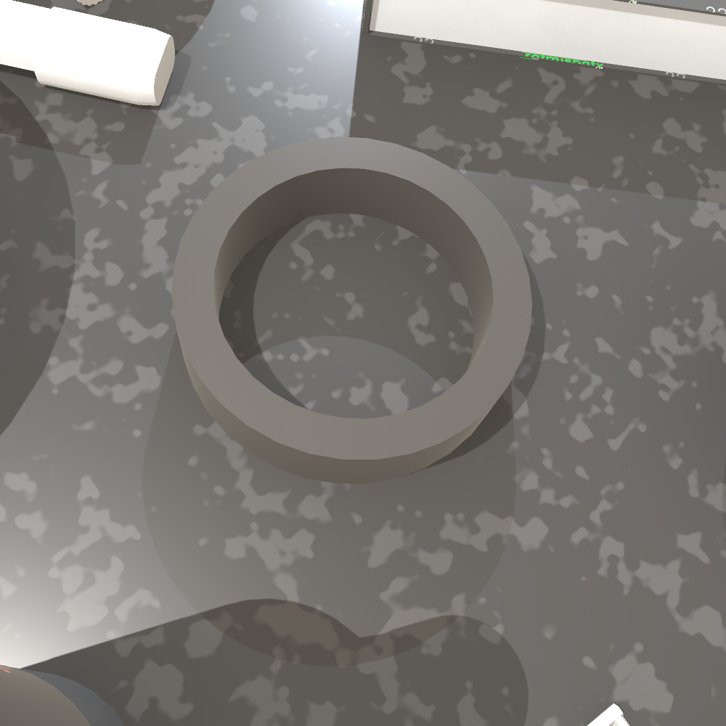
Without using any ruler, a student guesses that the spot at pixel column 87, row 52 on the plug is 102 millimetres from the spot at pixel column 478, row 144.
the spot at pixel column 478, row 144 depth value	279 millimetres
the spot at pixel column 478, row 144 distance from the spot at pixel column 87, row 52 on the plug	127 millimetres
